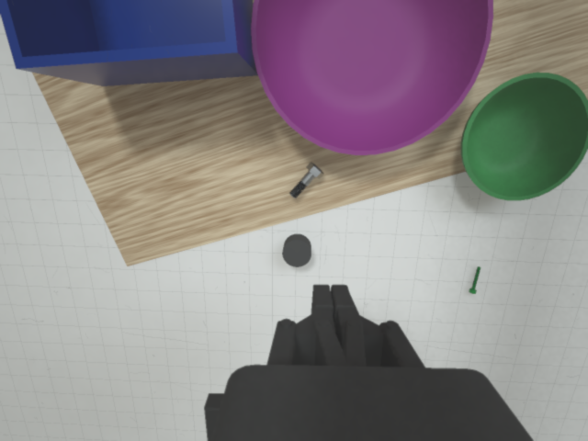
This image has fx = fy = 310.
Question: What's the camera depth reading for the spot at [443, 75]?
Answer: Roughly 212 millimetres from the viewpoint.

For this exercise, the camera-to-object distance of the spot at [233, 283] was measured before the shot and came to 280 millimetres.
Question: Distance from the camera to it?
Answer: The answer is 280 millimetres.

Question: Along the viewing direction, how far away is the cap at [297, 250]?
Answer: That's 251 millimetres.

